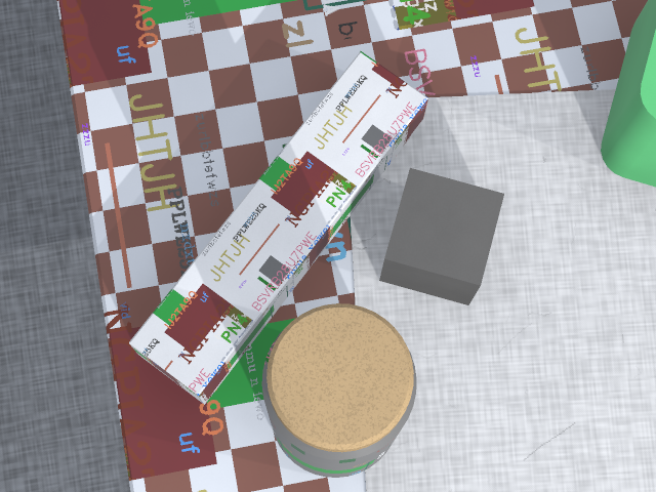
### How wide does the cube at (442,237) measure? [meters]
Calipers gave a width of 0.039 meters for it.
0.039

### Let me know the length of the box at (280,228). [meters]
0.156

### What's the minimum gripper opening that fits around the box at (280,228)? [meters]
0.039

